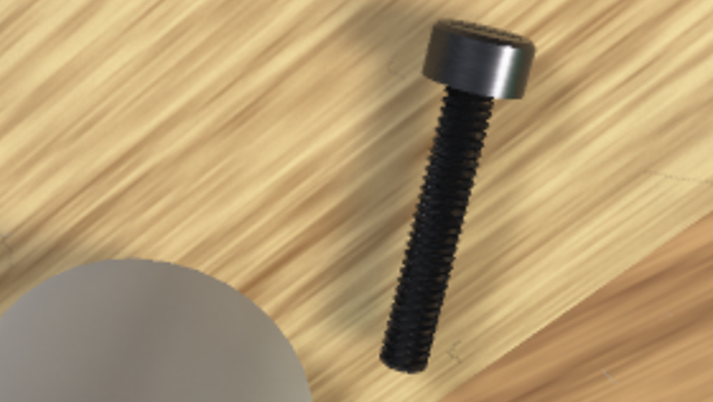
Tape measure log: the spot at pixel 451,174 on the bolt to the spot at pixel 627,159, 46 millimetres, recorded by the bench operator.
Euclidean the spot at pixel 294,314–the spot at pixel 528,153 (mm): 70
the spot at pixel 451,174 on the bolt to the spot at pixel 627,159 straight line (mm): 46
